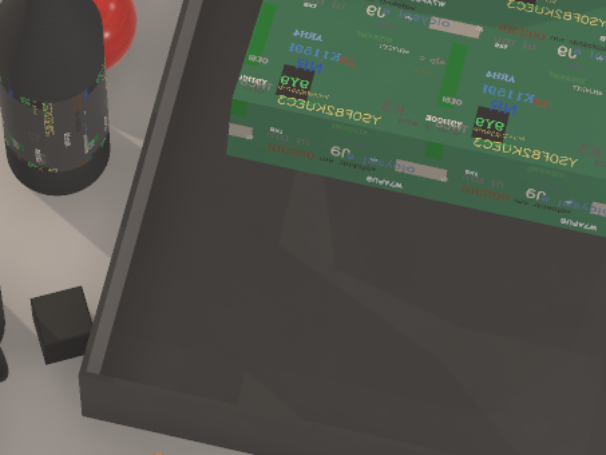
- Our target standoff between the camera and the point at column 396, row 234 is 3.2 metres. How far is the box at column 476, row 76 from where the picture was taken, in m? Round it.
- The box at column 476, row 76 sits about 2.4 metres away.
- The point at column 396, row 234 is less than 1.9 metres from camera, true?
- nope
